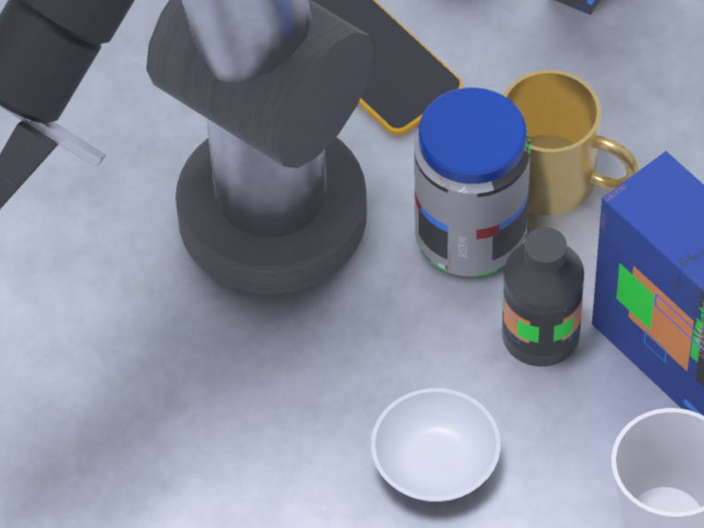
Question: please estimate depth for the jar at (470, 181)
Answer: 2.2 m

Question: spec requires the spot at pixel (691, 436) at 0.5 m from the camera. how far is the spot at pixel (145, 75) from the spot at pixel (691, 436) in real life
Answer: 0.5 m

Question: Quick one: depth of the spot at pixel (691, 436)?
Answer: 2.2 m

